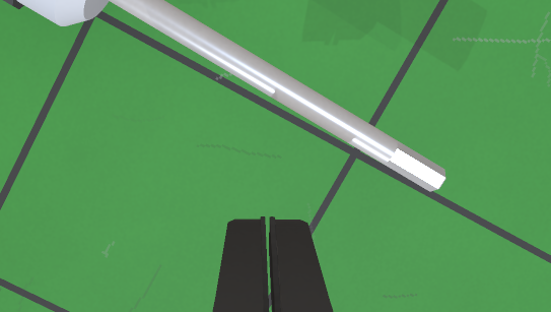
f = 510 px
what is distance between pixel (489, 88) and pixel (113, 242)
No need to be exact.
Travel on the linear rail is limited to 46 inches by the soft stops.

3 inches.

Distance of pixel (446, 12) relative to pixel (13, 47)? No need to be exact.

3 inches.

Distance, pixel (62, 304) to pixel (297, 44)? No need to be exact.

3 inches.

